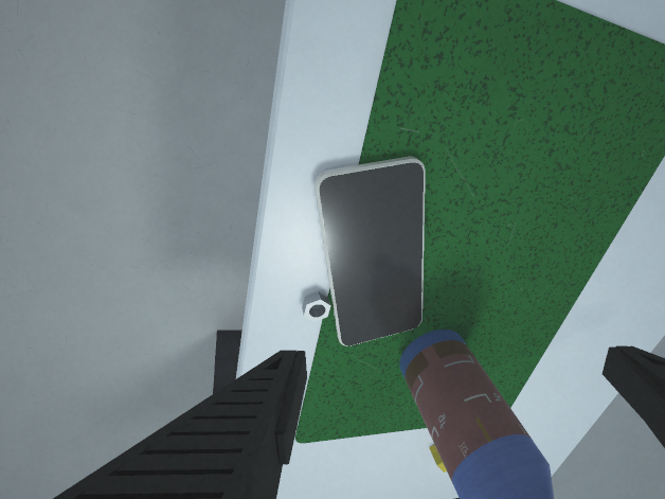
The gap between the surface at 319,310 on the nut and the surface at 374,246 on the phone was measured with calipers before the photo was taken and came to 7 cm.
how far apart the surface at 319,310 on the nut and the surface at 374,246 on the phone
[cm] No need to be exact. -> The 3D distance between the surface at 319,310 on the nut and the surface at 374,246 on the phone comes to 7 cm.
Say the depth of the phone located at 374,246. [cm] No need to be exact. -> Relative to the camera, the phone located at 374,246 sits at a depth of 27 cm.
